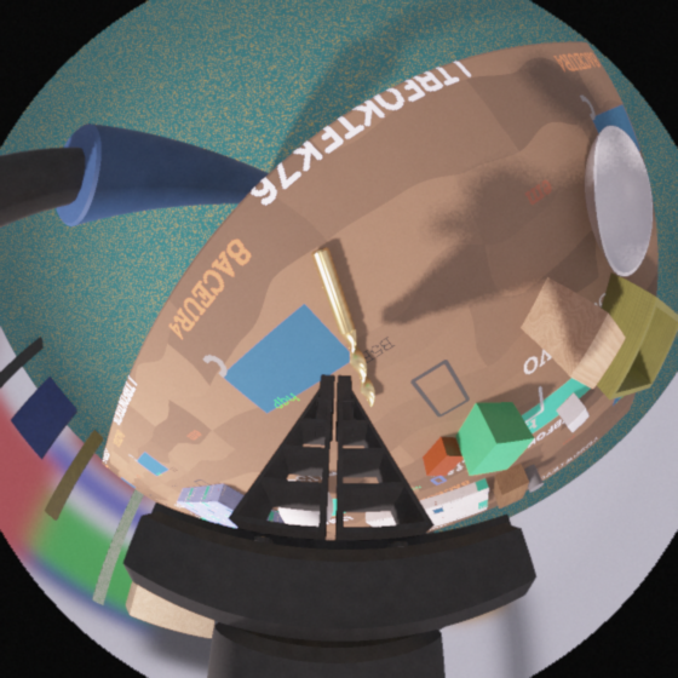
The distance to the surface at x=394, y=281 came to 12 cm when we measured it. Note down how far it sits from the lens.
12 cm
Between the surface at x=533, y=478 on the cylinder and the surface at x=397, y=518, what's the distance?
32.3 cm
